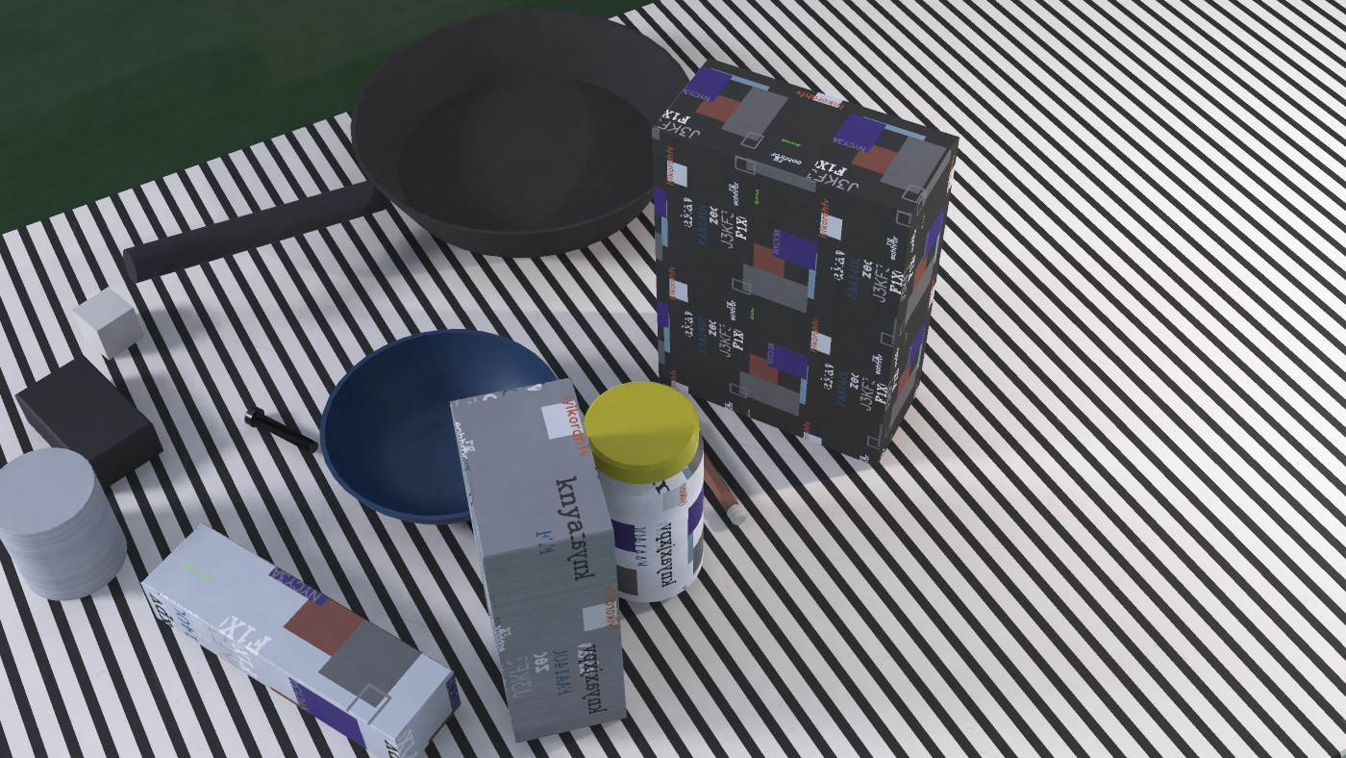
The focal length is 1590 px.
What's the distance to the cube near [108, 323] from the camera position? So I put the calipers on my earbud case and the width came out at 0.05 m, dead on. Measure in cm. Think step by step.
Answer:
Physical size ≈ 3.7 cm
Edge pixels: (84, 339), (132, 306)
Apparent size = √((132 − 84)² + (339 − 306)²) = 58 px
Distance from the camera = focal length × physical size / apparent size = 1590 × 3.7 / 58 = 101.4 cm
